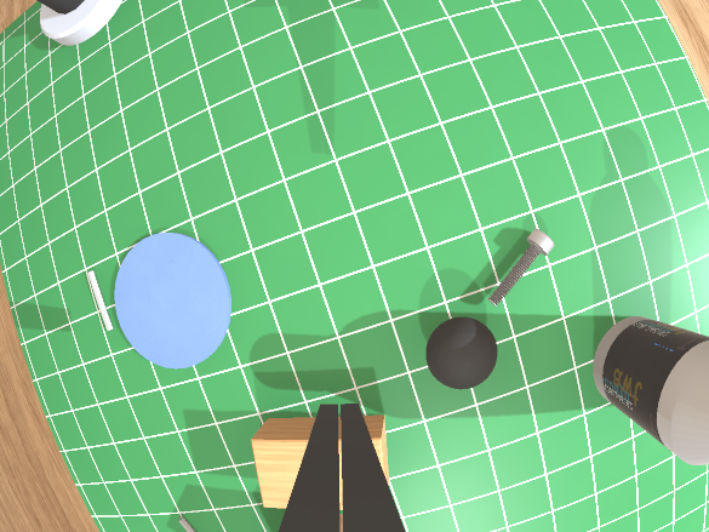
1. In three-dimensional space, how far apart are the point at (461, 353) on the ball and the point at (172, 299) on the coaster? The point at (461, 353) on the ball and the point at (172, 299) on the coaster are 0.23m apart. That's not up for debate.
0.23m
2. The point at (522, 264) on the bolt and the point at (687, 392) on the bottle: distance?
0.146m
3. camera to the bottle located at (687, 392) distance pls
0.175m
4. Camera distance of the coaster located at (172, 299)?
0.33m
